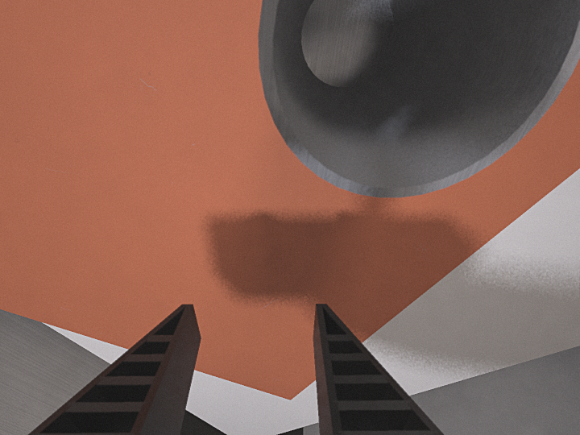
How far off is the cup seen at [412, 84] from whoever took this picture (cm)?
11.6 cm
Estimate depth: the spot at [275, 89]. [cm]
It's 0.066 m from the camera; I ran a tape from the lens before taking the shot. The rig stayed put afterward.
6.6 cm
